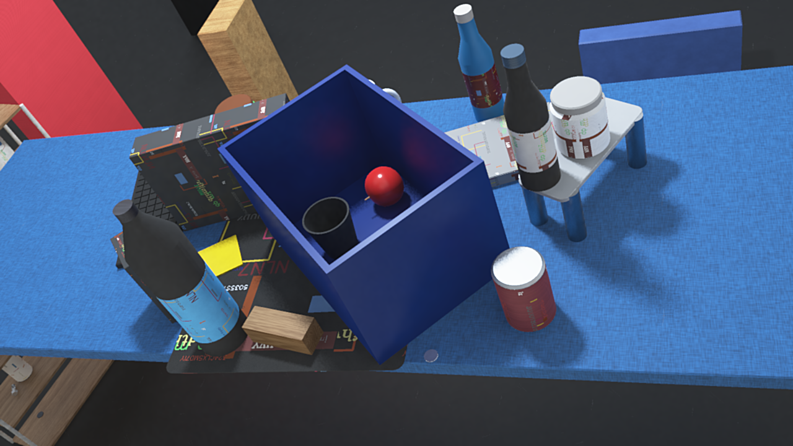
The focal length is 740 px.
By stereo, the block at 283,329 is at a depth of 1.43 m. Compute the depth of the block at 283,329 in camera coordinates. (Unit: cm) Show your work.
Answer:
Distance from the camera = 143.0 cm (given)
So the depth is 143.0 cm.
